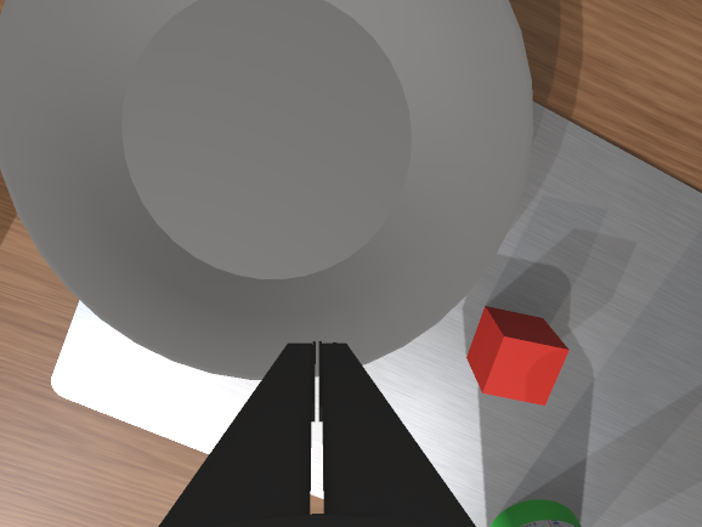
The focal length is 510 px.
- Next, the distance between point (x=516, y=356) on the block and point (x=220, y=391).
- 16.1 cm.
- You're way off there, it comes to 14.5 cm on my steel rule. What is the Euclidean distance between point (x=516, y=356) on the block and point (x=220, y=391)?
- 14.5 cm.
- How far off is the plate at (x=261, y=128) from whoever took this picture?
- 20.8 cm.
